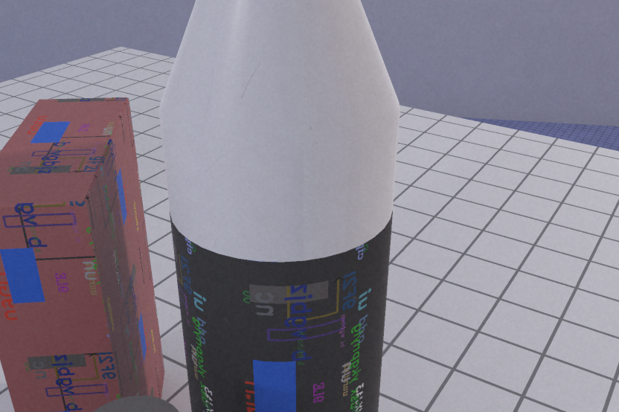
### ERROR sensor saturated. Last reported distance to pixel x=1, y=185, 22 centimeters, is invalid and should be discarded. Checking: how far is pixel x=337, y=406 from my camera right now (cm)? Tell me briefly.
Roughly 23.5 centimeters from the viewpoint.

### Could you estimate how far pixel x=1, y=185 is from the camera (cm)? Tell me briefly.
Roughly 22.3 centimeters.

